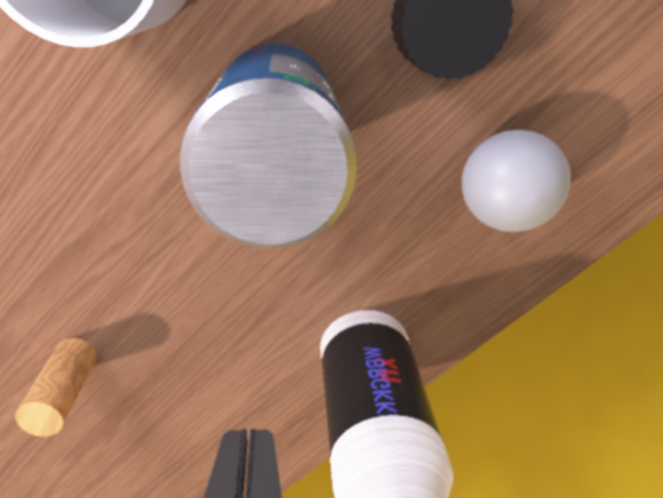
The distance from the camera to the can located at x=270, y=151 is 0.19 m.
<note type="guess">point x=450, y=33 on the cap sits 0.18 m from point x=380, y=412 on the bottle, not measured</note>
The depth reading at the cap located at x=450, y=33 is 0.26 m.
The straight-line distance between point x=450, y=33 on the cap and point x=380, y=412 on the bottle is 0.2 m.
